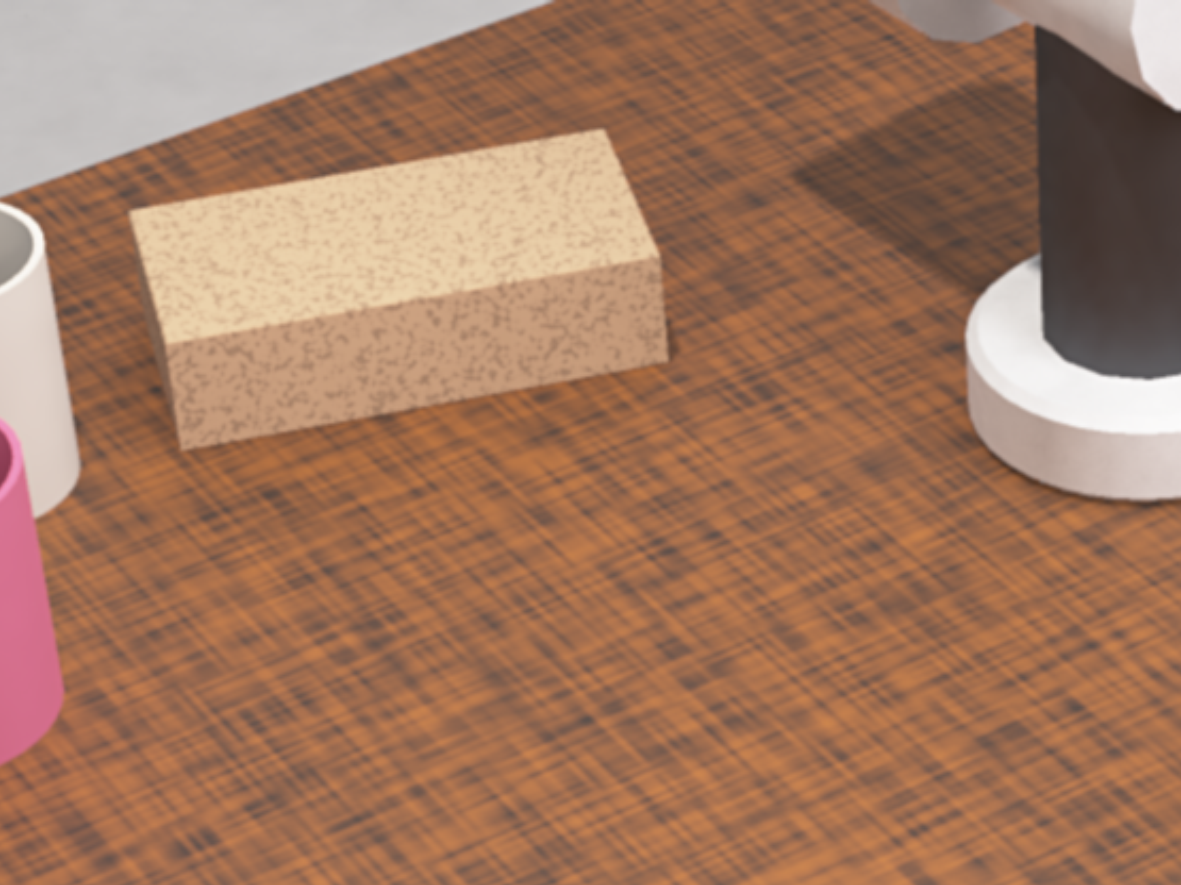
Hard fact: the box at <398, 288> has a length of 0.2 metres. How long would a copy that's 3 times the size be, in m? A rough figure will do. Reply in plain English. That comes to 0.6 metres.
